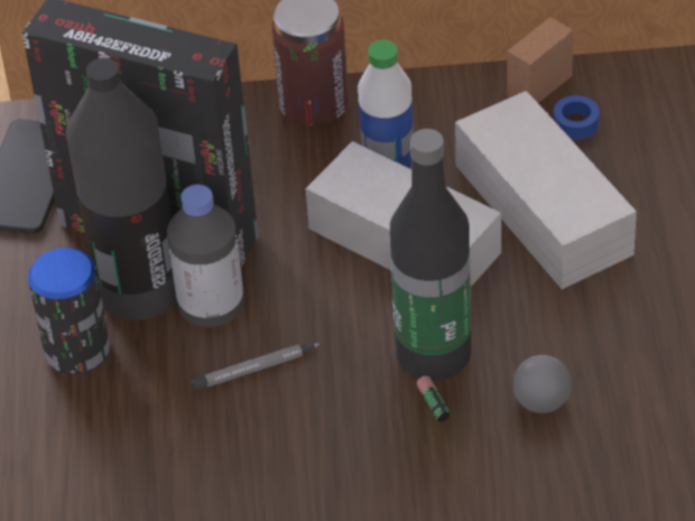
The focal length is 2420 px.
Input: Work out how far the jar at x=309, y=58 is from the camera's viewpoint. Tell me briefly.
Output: 8.4 ft.
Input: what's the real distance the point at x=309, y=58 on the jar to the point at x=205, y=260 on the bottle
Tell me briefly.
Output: It's about 1 ft.
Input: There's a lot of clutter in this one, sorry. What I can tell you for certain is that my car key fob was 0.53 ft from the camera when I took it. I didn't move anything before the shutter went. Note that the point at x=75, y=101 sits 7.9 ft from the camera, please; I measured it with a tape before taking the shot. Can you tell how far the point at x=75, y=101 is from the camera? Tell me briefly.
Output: 7.9 ft, as you mentioned.
